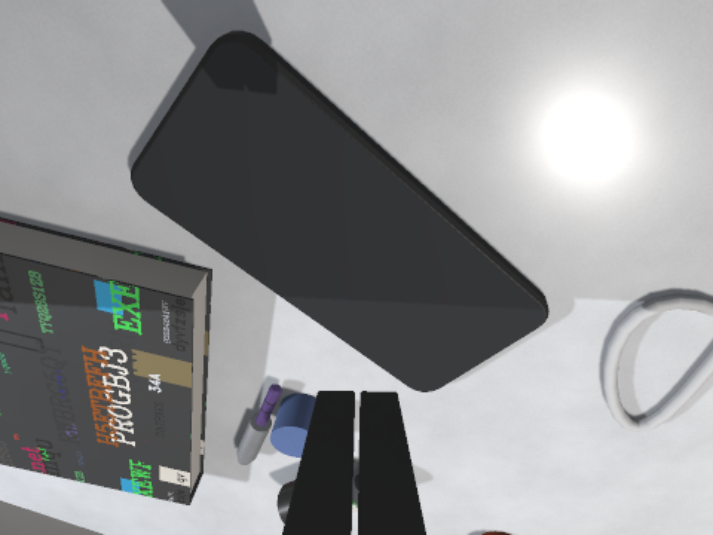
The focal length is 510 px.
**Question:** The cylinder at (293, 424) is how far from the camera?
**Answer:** 24.4 centimetres

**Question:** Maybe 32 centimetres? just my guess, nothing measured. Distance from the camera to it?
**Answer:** 24.4 centimetres

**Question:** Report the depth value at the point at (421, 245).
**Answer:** 18.8 centimetres

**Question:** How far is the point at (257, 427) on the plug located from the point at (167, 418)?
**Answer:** 4.4 centimetres

